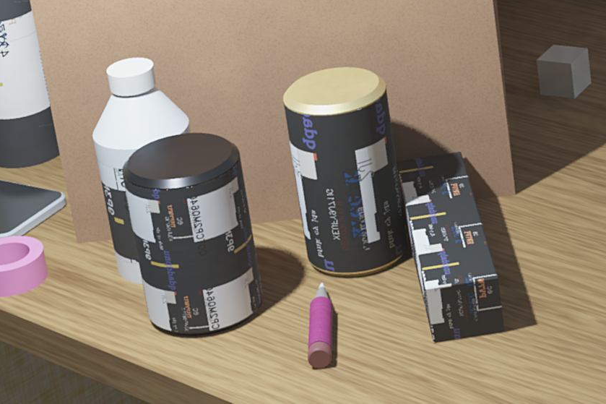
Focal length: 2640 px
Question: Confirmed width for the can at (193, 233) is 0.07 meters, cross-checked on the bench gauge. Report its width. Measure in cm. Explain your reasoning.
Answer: Actual span ~ 7.0 cm (from the question)
So the width is 7.0 cm.
